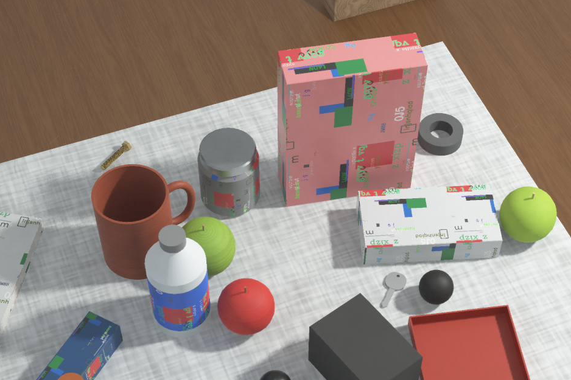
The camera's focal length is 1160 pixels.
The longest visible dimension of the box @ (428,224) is 0.18 m.
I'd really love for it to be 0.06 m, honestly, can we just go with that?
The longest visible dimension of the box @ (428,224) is 0.18 m.
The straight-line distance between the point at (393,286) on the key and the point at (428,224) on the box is 0.09 m.
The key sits 1.44 m from the camera.
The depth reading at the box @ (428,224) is 1.45 m.
